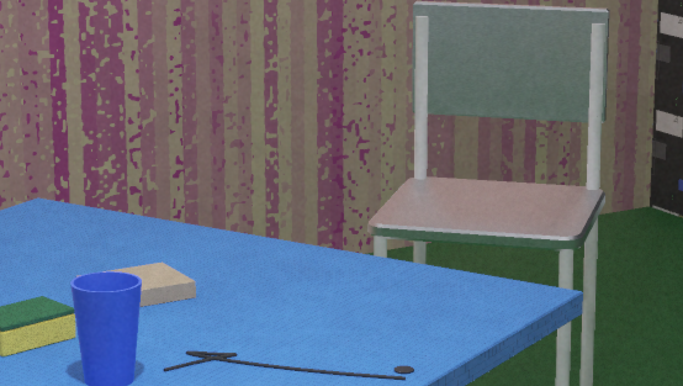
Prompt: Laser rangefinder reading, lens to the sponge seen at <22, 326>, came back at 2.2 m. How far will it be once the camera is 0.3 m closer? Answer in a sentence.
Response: Going by the figure you gave, it's 1.9 m.

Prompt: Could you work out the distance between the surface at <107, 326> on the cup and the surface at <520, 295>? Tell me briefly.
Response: 0.6 m

